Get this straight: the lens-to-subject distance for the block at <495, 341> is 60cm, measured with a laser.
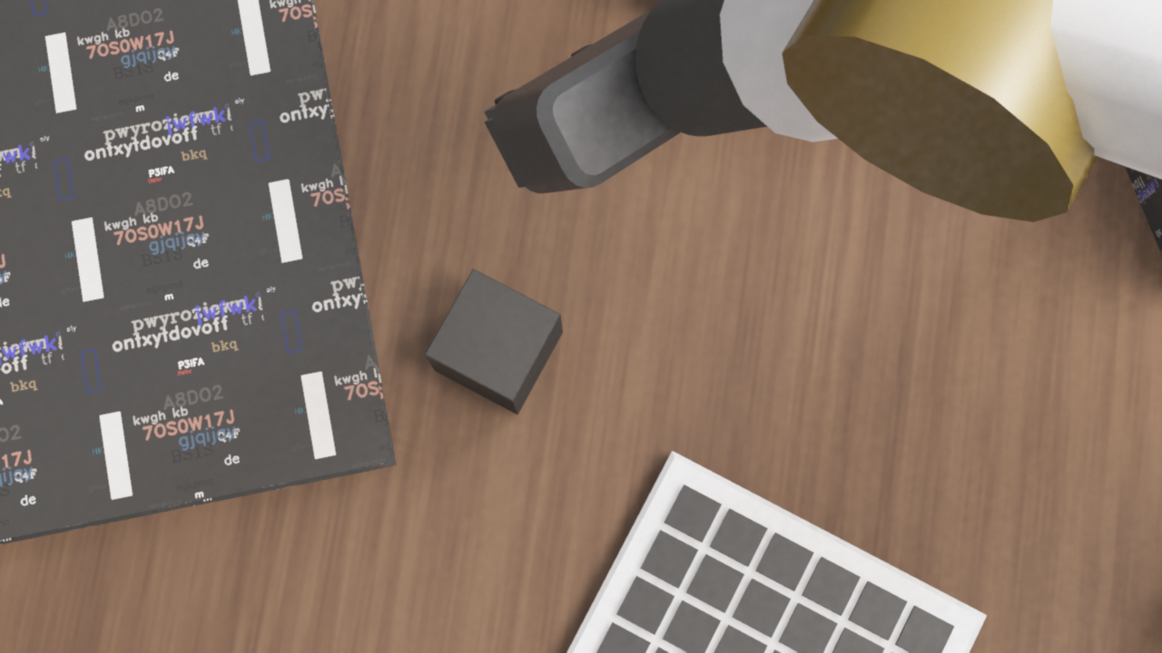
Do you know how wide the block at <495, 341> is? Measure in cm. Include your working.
Depth = 60.0 cm, as given
Edge pixels: (447, 315), (543, 367)
Size in pixels = √((543 − 447)² + (367 − 315)²) = 109 px
Focal length ≈ 1610 px
Real size = depth × size in pixels ÷ focal length = 60.0 × 109 ÷ 1610 = 4.1 cm
